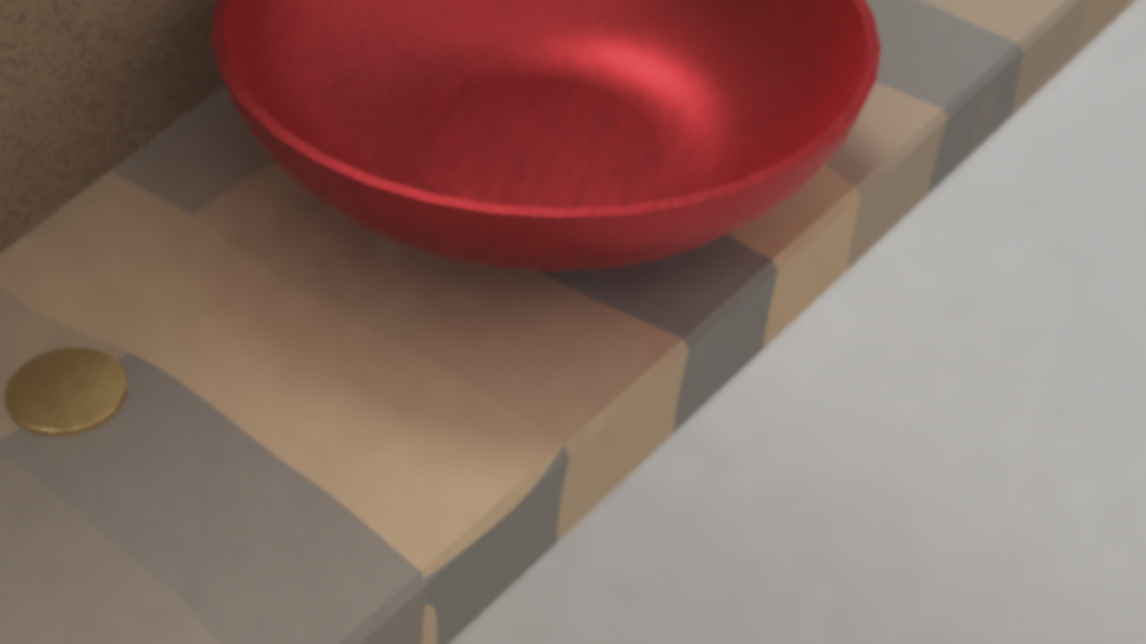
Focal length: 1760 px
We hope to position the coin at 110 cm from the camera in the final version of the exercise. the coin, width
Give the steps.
Distance ≈ 37.6 cm
Endpoints: (6, 391), (126, 391)
Apparent size = 126 − 6 = 120 px
Physical size = distance × apparent size ÷ focal length = 37.6 × 120 ÷ 1760 = 2.6 cm
